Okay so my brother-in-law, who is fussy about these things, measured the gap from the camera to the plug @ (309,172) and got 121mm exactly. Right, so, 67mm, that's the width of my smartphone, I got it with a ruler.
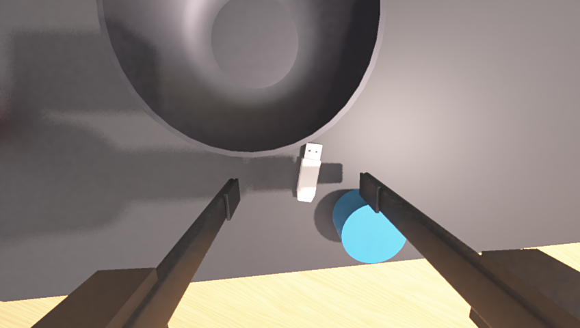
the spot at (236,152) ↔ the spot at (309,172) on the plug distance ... 46mm
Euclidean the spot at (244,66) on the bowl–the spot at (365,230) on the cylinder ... 106mm
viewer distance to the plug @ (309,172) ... 121mm
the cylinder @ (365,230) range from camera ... 112mm
